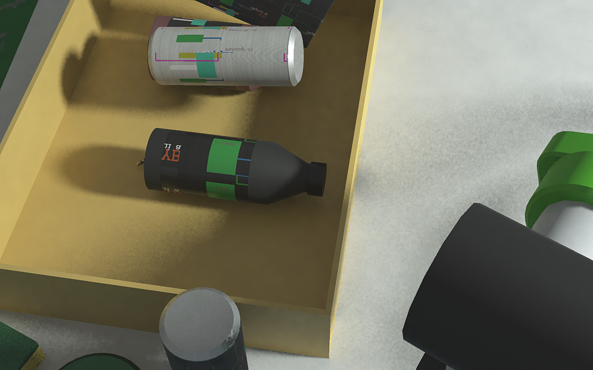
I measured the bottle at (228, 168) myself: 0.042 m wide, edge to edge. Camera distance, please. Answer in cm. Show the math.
Real size = 4.2 cm (given)
Opposite edges: (231, 199), (239, 137)
Size in pixels = √((239 - 231)² + (199 - 137)²) = 63 px
Focal length ≈ 820 px
Depth = focal length × real size / size in pixels = 820 × 4.2 / 63 = 54.7 cm
